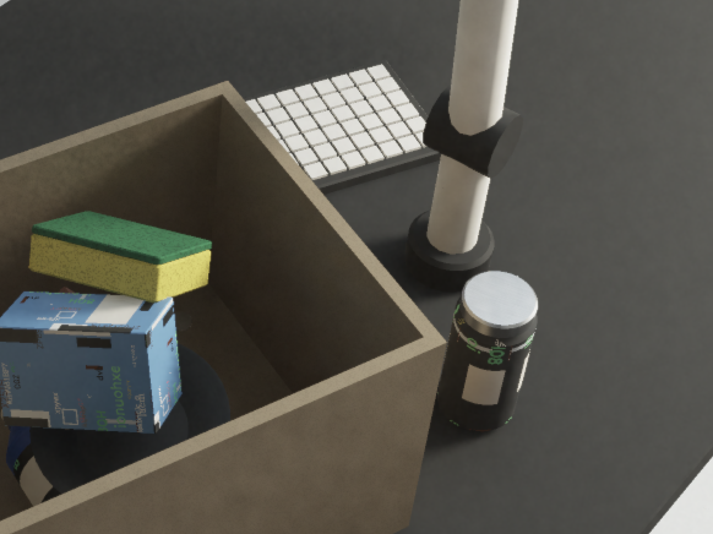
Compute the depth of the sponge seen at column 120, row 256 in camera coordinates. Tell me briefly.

1.42m from the camera.

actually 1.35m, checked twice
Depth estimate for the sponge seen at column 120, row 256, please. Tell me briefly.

1.35m from the camera.

